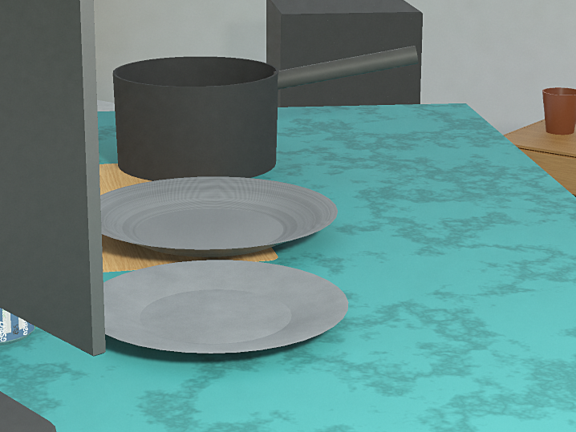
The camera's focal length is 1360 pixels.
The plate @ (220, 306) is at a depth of 118.2 cm.
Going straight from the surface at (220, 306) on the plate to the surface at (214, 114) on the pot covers 42.4 cm.
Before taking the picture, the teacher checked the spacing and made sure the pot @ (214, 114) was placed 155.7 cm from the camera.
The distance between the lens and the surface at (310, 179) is 160.3 cm.
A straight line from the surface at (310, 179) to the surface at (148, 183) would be 21.2 cm long.
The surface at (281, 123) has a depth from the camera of 188.2 cm.
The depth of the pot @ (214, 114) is 155.7 cm.
